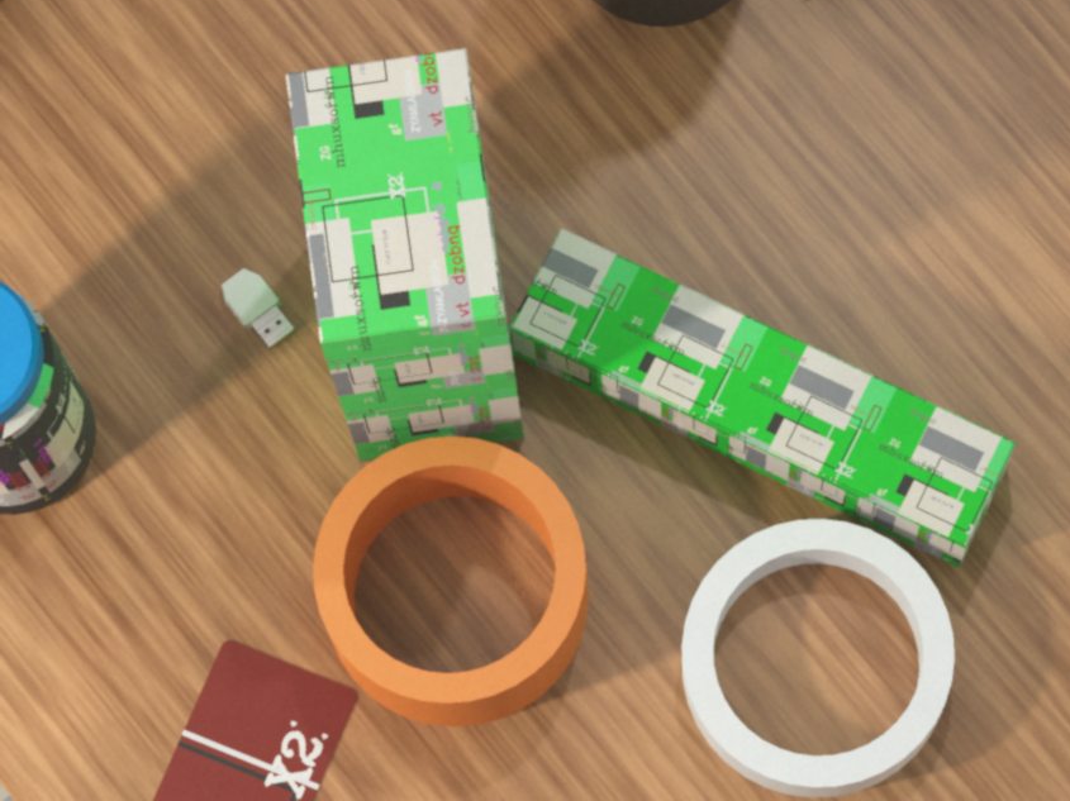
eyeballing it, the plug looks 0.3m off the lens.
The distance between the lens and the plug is 1.4m.
